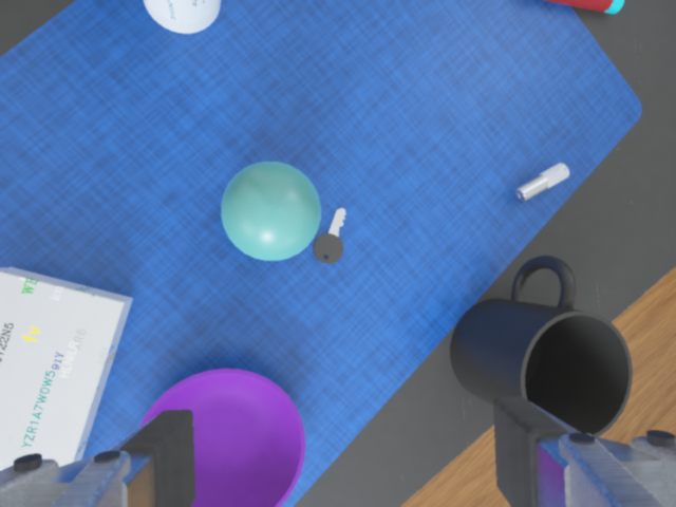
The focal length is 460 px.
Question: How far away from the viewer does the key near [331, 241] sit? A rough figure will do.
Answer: 14 inches.

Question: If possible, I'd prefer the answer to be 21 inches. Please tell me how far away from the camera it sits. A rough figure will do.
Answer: 14 inches.

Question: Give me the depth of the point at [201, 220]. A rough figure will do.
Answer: 13 inches.

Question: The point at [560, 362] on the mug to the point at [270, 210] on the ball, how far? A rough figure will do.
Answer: 10 inches.

